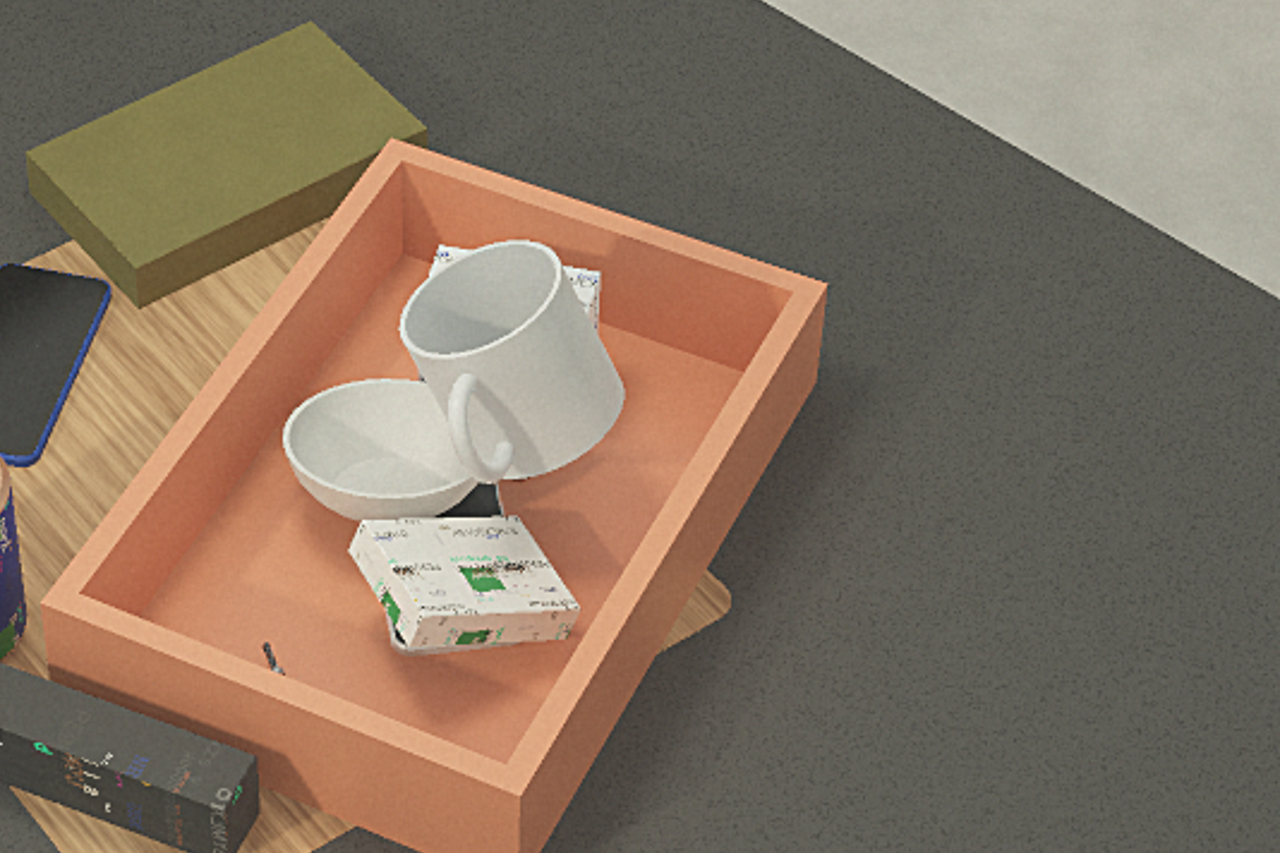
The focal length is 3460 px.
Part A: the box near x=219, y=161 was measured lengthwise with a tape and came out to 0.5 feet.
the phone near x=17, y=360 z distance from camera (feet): 4.6
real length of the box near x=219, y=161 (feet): 0.5
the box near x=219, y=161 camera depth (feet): 4.8
